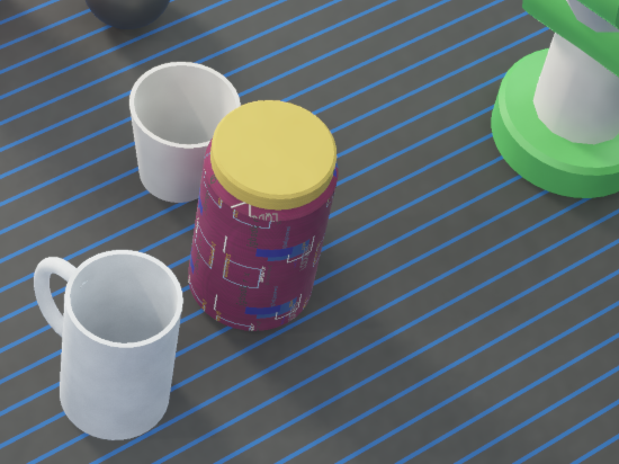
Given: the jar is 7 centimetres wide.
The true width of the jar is 7 centimetres.
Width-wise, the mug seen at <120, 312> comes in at 6 centimetres.
